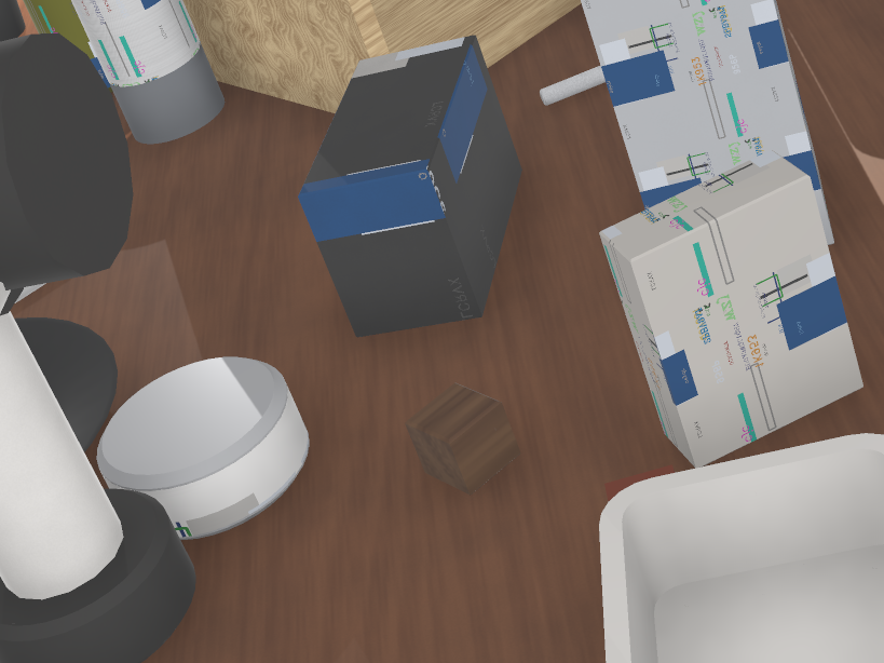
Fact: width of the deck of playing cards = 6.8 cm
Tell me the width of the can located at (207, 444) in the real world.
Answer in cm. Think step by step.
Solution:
Distance from the camera ≈ 74.4 cm
Edge pixels: (123, 488), (294, 403)
Size in the image = sqrt((294 - 123)^2 + (488 - 403)^2) = 191 px
Focal length ≈ 1830 px
Physical size = distance from the camera * size in the image / focal length = 74.4 * 191 / 1830 = 7.8 cm
